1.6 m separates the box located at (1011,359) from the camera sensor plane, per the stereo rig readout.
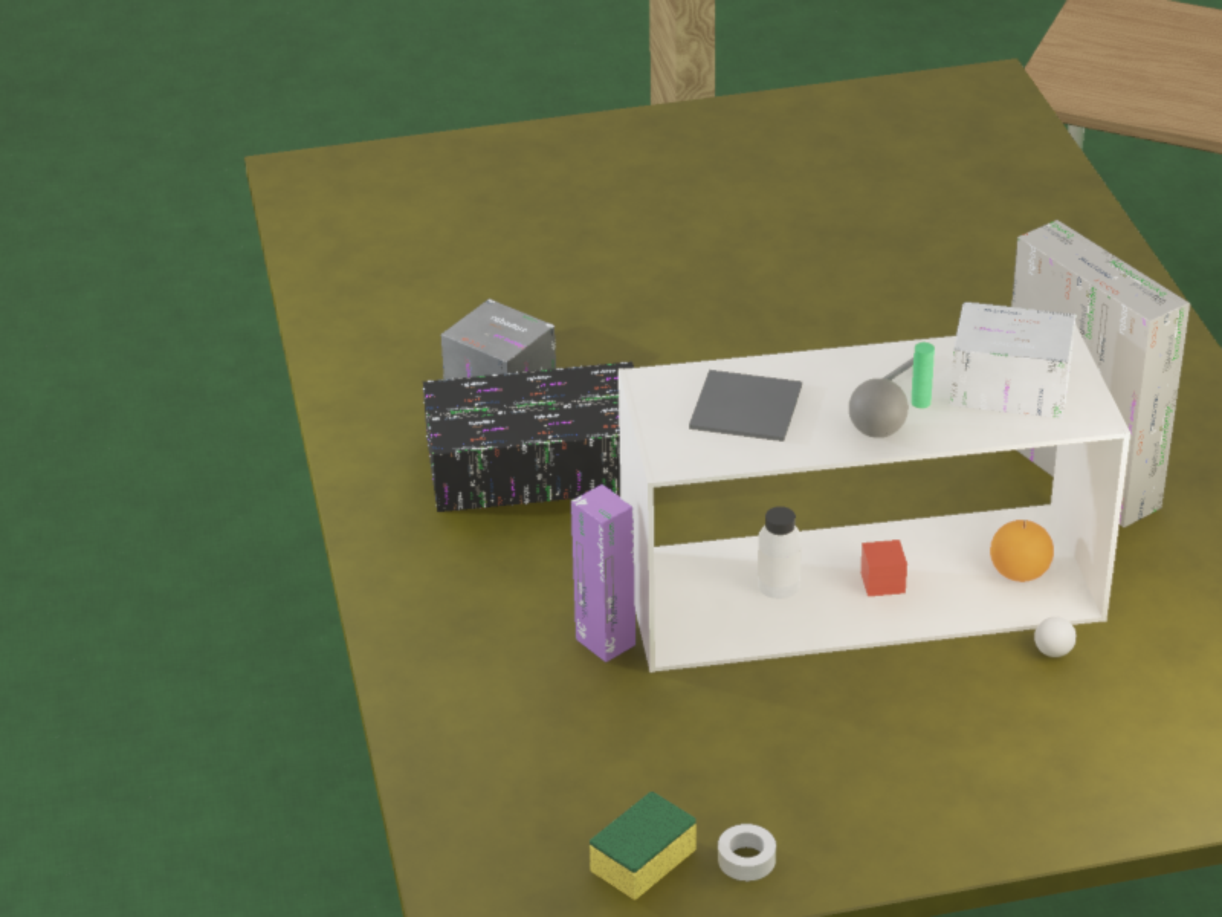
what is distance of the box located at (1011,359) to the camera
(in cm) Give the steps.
Distance from the camera ≈ 160.0 cm (your figure)
So the depth is 160.0 cm.
